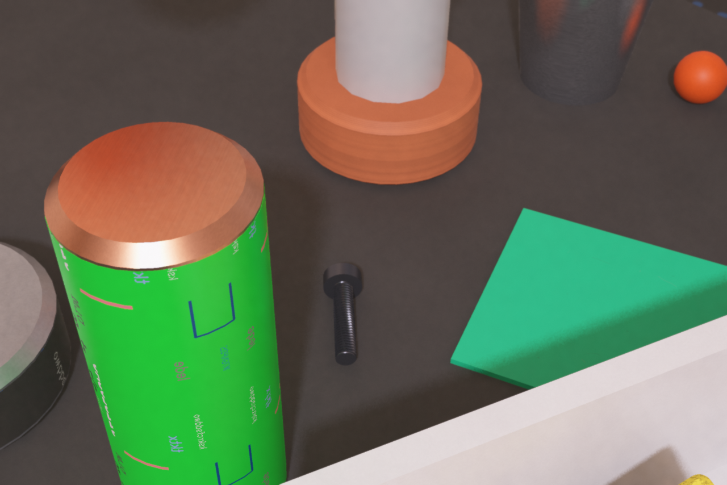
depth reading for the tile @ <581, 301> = 39.3 cm
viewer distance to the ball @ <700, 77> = 47.5 cm
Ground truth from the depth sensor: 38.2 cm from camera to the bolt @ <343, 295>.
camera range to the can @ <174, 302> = 23.5 cm
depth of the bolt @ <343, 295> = 38.2 cm
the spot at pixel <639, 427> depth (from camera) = 29.1 cm
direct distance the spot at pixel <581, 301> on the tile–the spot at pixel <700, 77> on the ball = 14.9 cm
